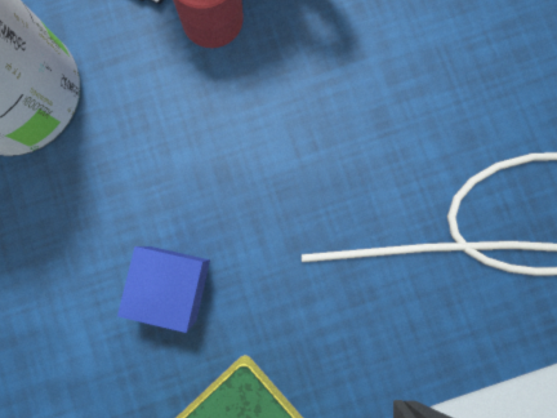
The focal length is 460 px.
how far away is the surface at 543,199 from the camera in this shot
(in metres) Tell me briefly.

About 0.22m from the camera.

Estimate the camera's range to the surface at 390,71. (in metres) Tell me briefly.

About 0.23m.

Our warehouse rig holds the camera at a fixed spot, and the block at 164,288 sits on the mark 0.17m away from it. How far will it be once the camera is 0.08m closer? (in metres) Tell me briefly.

Going by the figure you gave, it's 0.09m.

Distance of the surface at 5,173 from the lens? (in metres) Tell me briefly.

That's 0.2m.

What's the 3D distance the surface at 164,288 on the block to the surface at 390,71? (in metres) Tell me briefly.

It comes to 0.14m.

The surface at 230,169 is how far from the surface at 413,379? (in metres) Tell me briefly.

It comes to 0.12m.

